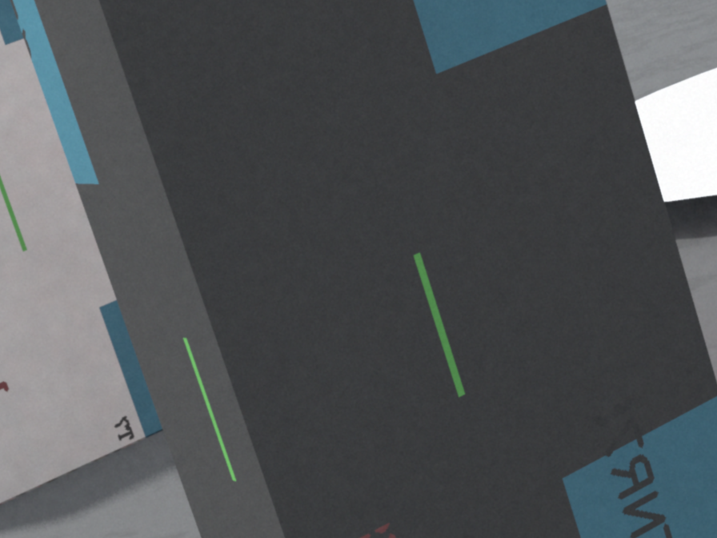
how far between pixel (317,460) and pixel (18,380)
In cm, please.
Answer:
around 29.9 cm
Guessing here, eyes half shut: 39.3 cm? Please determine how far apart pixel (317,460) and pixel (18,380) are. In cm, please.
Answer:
around 29.9 cm
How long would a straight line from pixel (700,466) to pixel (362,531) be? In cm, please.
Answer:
around 7.5 cm
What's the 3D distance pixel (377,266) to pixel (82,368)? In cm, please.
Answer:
around 30.3 cm
